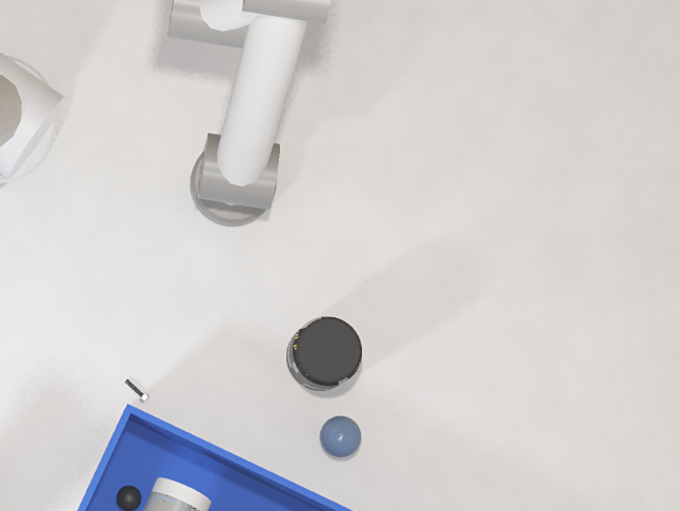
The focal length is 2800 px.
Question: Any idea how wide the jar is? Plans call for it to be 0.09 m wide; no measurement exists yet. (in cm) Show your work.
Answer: Depth ≈ 281.0 cm
Opposite edges: (297, 380), (350, 327)
Size in the image = √((350 - 297)² + (380 - 327)²) = 75 px
Actual size = depth × size in the image / focal length = 281.0 × 75 / 2800 = 7.5 cm
